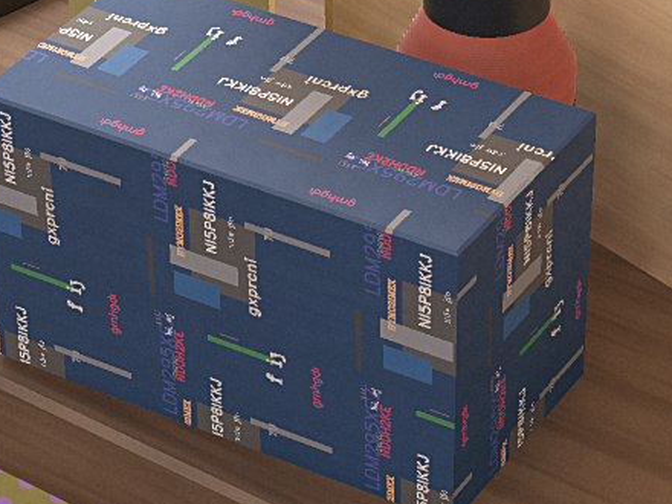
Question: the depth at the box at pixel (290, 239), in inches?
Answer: approx. 26.5 in

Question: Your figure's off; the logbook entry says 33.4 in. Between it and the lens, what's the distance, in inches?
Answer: 33.4 in

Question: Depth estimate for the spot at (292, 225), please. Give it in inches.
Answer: approx. 33.3 in

